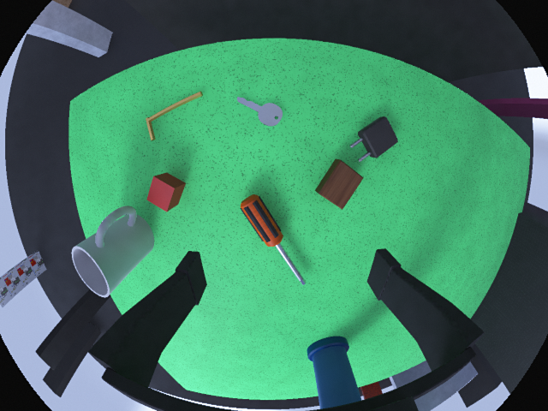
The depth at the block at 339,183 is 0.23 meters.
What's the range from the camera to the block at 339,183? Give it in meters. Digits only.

0.23

